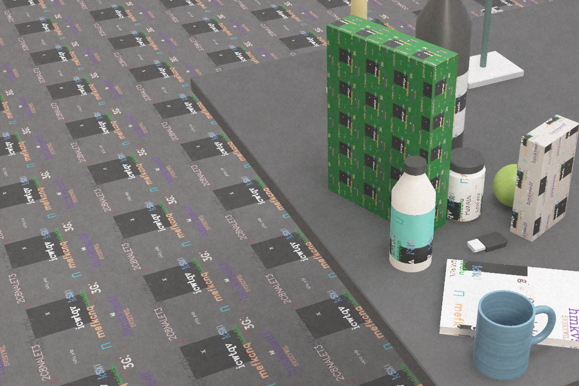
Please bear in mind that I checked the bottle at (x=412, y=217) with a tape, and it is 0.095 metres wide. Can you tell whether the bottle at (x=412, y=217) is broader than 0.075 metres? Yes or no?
yes
